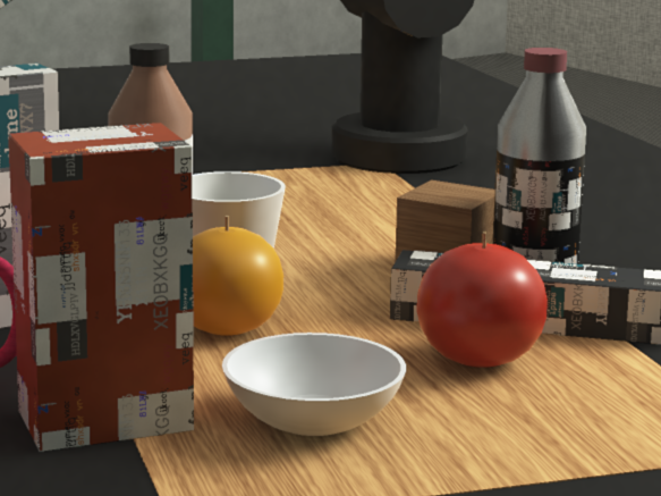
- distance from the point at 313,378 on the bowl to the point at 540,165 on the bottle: 25.3 cm
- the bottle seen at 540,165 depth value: 110.8 cm
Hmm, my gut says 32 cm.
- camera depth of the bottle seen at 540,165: 110.8 cm
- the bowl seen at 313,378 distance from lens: 96.7 cm
